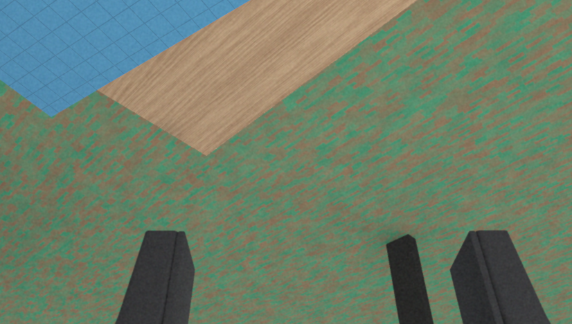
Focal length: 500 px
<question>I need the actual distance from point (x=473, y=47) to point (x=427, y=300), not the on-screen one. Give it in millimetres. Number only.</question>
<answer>911</answer>
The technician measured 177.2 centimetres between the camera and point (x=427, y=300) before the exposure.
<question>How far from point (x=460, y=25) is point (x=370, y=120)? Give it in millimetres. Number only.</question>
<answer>368</answer>
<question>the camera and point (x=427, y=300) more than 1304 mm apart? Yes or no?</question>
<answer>yes</answer>
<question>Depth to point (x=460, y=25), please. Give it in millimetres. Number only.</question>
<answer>1223</answer>
